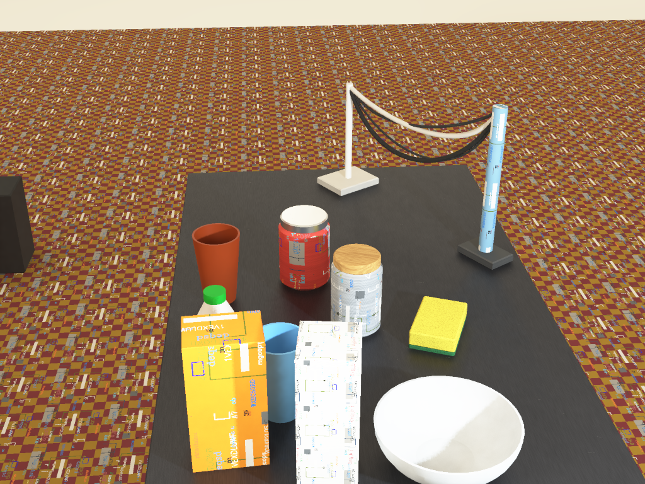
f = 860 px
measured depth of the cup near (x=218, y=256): 1.297 m
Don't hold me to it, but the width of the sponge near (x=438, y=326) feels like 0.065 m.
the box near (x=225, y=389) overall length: 0.191 m
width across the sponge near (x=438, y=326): 0.071 m
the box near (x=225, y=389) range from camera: 0.976 m
